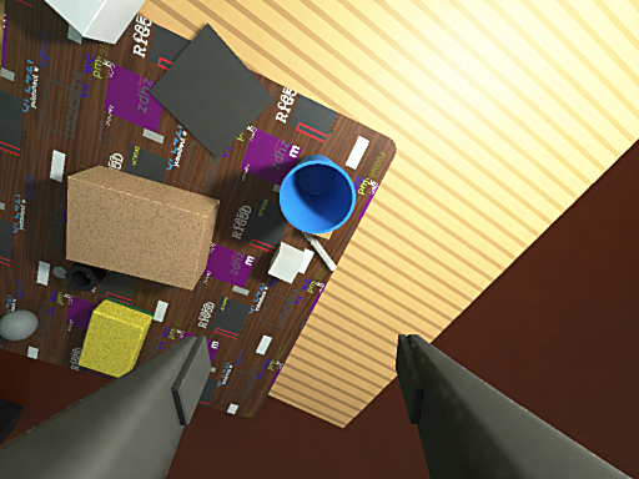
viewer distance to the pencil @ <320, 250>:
45 cm
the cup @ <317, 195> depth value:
43 cm
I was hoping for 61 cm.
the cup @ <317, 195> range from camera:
43 cm
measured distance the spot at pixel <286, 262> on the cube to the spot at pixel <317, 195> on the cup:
10 cm
